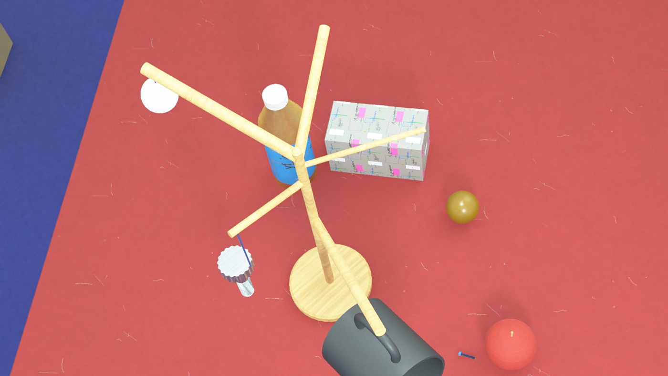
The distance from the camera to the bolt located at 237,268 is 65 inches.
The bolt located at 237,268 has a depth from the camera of 65 inches.
